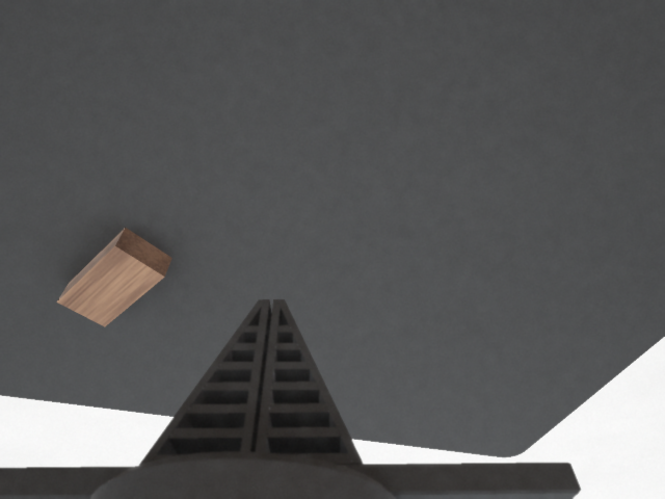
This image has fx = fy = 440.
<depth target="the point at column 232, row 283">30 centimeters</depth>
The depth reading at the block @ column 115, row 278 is 27 centimeters.
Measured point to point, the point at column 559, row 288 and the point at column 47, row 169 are 33.2 centimeters apart.
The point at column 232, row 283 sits 30 centimeters from the camera.
